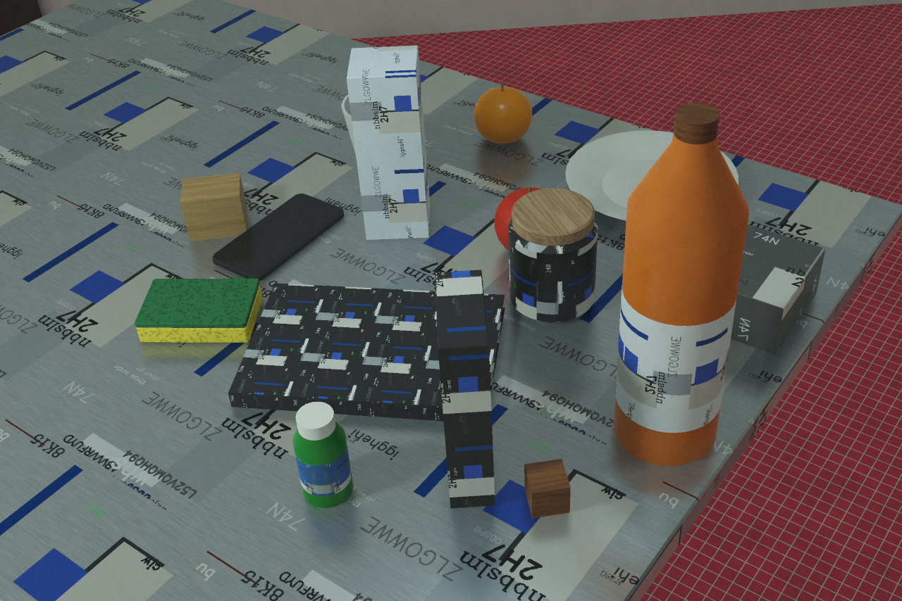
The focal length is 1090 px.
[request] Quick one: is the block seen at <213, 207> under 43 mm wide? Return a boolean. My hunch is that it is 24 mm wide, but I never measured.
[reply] False
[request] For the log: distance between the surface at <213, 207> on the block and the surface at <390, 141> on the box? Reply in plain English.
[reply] The distance is about 215 mm.
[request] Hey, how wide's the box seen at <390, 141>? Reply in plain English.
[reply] Close to 72 mm.
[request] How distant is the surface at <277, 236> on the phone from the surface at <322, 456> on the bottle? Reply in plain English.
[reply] Close to 387 mm.
